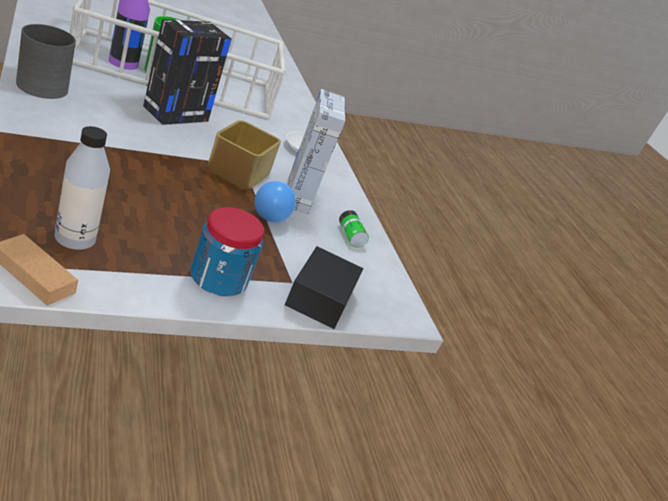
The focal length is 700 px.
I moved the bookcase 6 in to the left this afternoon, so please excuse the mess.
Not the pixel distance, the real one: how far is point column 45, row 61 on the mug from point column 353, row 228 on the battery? 22.8 in
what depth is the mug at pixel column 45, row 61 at 45.2 in
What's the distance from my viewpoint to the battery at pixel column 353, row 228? 44.9 in
